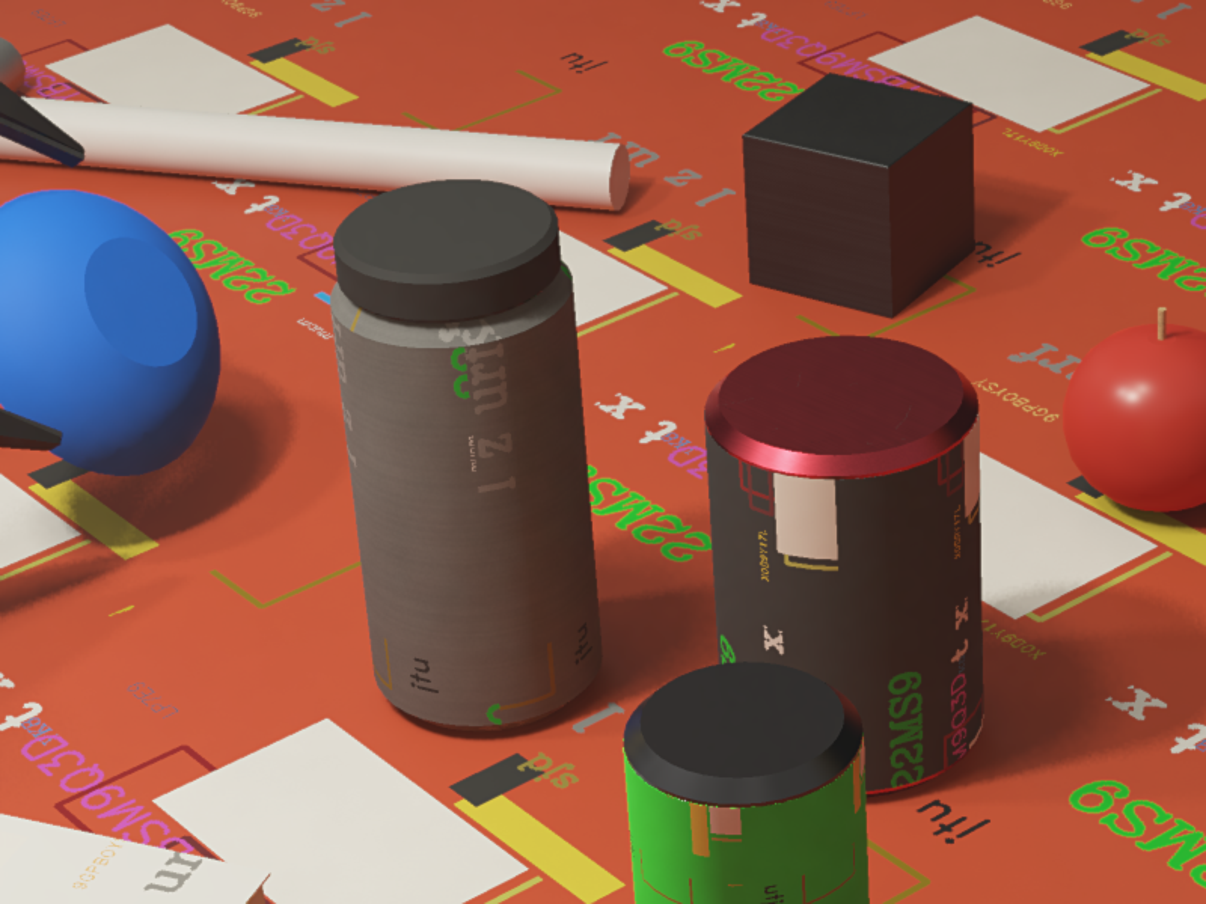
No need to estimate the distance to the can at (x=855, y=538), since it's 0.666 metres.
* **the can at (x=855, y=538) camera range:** 0.666 metres.
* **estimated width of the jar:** 0.048 metres.
